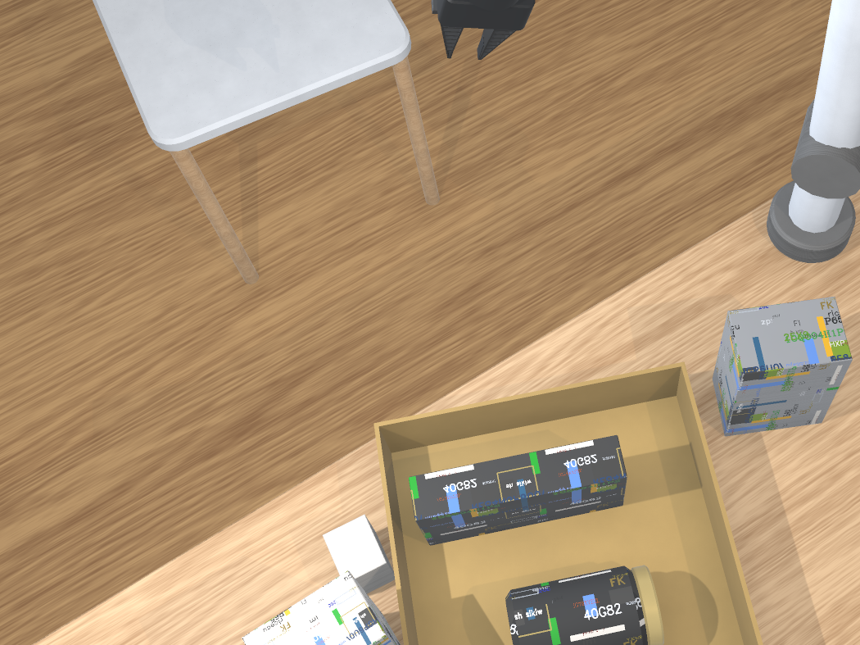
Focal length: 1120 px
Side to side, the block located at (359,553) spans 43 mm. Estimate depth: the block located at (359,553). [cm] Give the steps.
Real span ≈ 4.3 cm (given)
Opposite edges: (336, 568), (381, 546)
Span in pixels = √((381 − 336)² + (568 − 546)²) = 50 px
Depth = focal length × real span / span in pixels = 1120 × 4.3 / 50 = 96.3 cm
